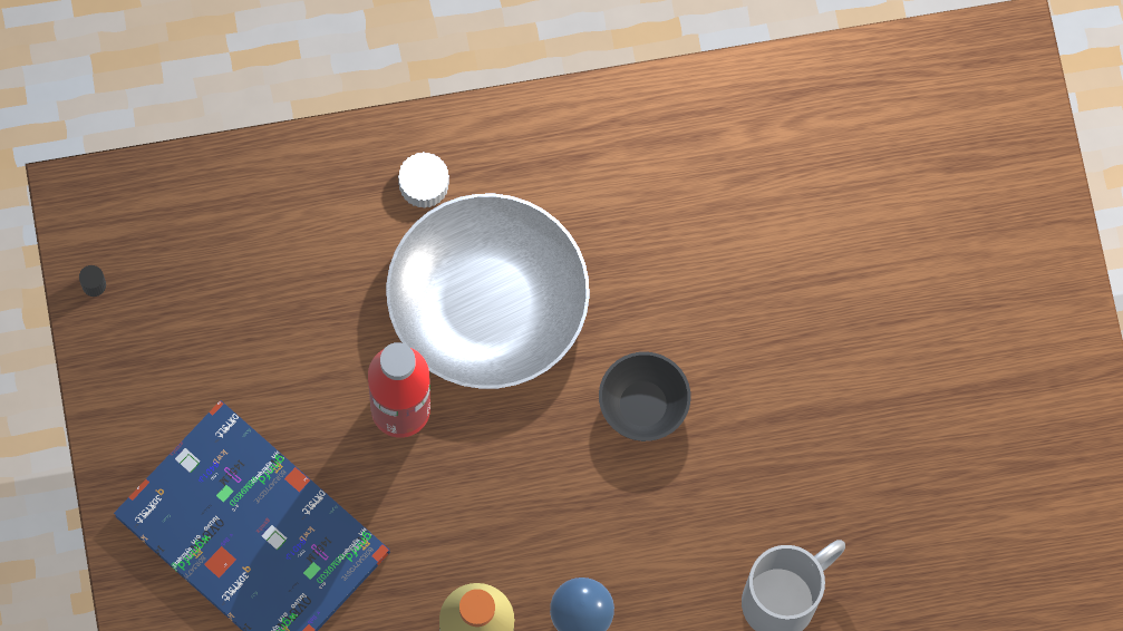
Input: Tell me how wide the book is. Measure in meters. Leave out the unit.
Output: 0.14
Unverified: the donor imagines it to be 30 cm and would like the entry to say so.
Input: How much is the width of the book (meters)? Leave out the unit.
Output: 0.14
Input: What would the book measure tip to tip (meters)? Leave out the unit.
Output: 0.21
